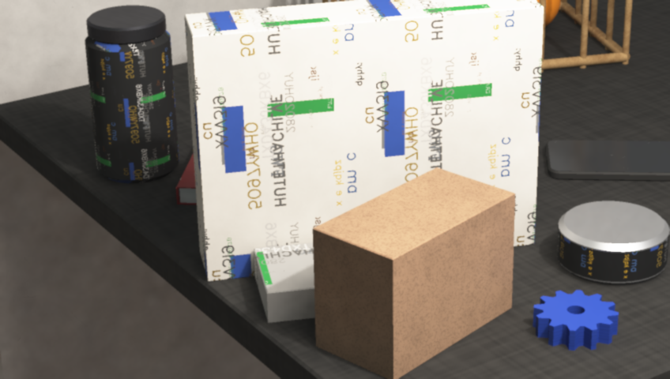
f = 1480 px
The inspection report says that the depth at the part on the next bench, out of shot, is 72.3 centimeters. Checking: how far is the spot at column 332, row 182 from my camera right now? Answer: 113.3 centimeters
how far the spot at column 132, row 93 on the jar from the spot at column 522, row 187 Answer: 35 centimeters
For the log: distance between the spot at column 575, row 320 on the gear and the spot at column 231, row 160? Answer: 27.9 centimeters
